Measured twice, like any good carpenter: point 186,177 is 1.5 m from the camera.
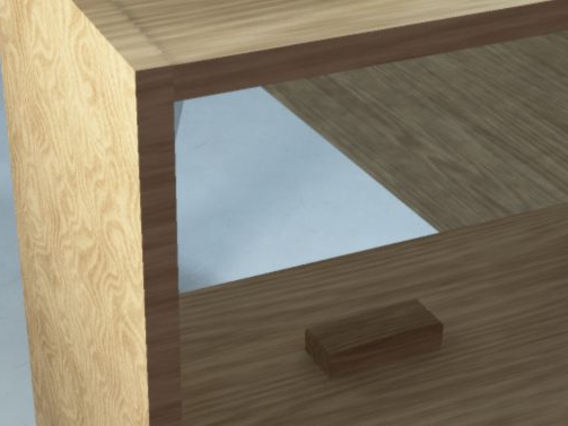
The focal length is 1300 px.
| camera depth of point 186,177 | 1.5 m |
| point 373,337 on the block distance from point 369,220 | 0.687 m |
